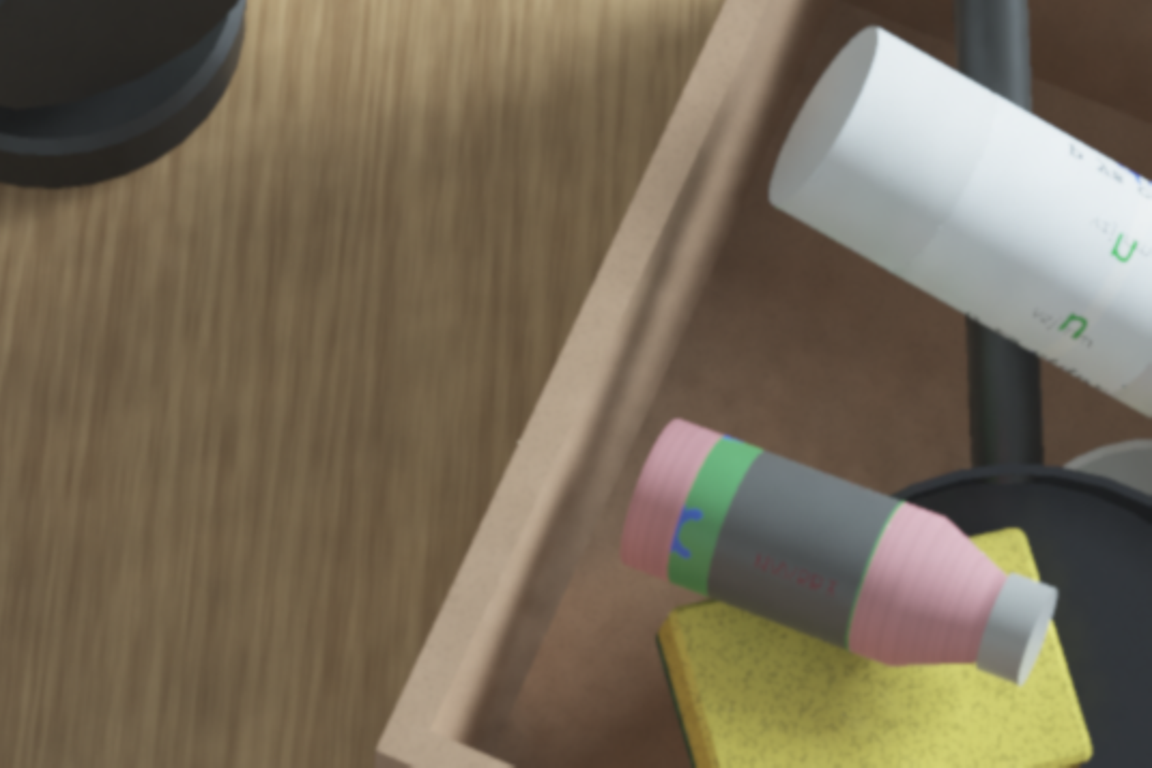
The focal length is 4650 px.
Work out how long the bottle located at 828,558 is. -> Approx. 0.12m.
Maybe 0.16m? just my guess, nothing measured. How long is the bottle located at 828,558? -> Approx. 0.12m.
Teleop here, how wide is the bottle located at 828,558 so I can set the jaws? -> Approx. 0.05m.
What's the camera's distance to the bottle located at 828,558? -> Approx. 1.34m.
